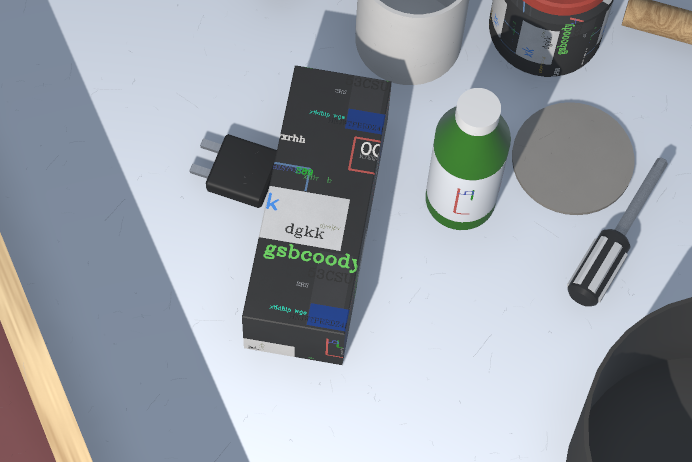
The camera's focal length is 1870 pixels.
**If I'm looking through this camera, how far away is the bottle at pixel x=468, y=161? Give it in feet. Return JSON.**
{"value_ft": 4.2}

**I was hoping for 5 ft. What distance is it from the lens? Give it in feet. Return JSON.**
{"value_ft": 4.2}

